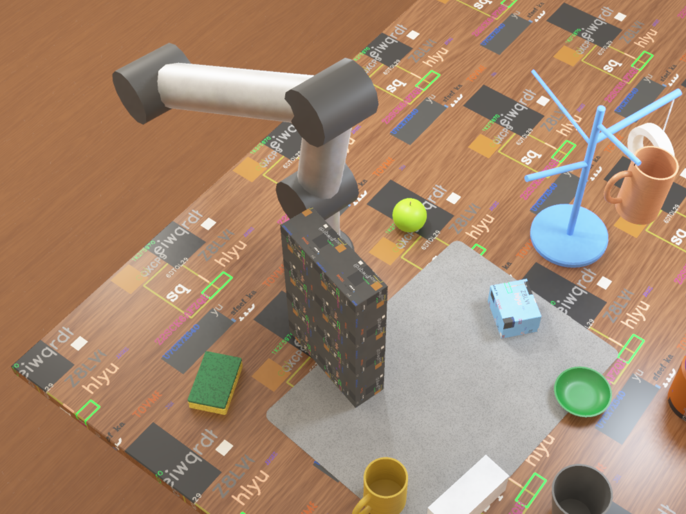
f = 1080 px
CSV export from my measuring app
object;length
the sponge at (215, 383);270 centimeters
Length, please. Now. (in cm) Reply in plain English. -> It looks closer to 10 centimeters, so I'd double-check that 270 centimeters.
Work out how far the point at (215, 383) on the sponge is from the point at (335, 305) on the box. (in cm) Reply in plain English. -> Roughly 30 centimeters in a straight line.
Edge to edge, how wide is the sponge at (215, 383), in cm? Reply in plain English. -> Approximately 7 centimeters.
